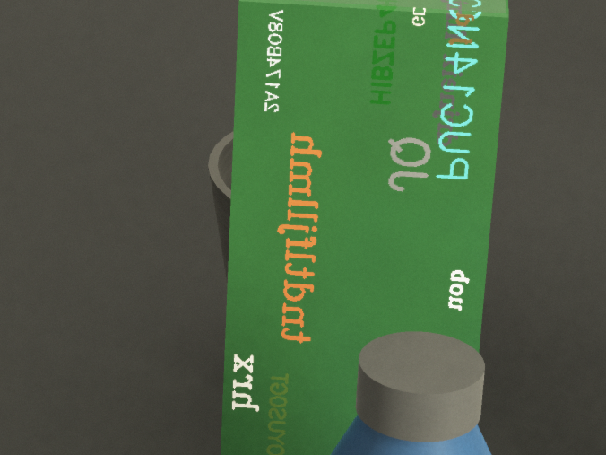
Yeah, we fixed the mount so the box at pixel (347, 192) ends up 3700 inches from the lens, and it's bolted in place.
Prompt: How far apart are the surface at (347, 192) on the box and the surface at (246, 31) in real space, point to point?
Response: ~2 inches.

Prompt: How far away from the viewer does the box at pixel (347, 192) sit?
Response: That 3700 inches doesn't fit this picture. I'd estimate 27.8 inches.

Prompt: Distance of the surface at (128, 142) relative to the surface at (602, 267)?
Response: ~7.7 inches.

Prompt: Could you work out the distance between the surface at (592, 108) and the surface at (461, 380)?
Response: ~18.8 inches.

